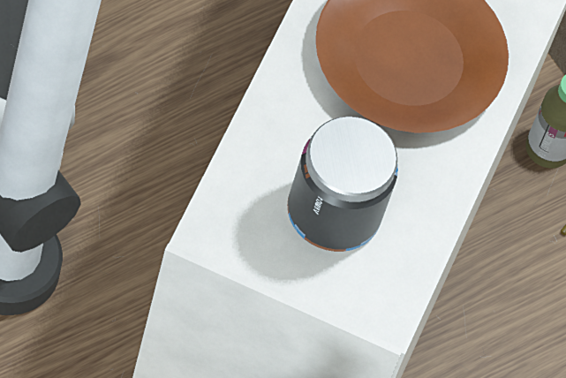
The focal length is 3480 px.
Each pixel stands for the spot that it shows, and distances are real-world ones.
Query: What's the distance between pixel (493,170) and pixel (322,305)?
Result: That's roughly 37 centimeters.
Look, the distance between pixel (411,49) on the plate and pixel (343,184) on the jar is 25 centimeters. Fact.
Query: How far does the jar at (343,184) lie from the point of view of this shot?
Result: 311 centimeters from the camera.
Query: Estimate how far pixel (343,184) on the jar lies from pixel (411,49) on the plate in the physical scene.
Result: It's 25 centimeters, as stated.
